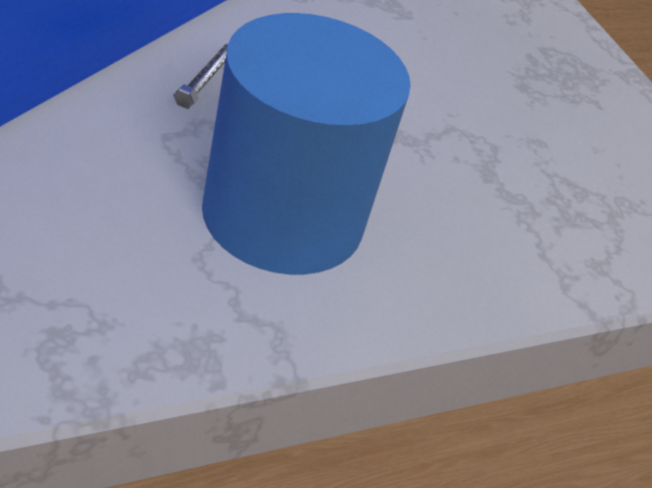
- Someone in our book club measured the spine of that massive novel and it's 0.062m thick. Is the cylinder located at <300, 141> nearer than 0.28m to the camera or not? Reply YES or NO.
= YES.
